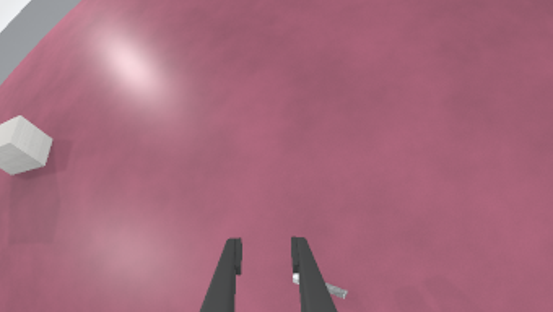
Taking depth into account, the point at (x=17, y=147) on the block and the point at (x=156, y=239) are 194 mm apart.
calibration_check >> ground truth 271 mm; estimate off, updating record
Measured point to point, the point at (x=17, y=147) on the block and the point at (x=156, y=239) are 271 mm apart.
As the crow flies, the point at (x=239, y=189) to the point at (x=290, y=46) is 175 mm.
